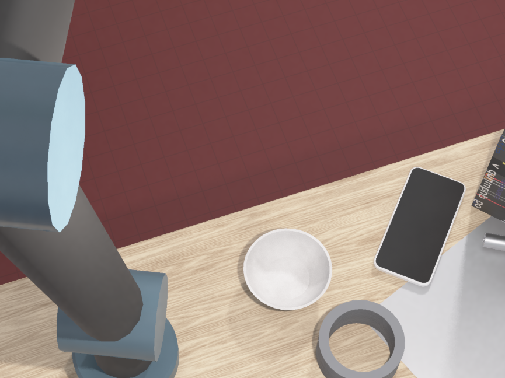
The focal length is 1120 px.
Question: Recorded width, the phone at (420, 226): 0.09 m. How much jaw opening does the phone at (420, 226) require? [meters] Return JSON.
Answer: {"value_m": 0.09}

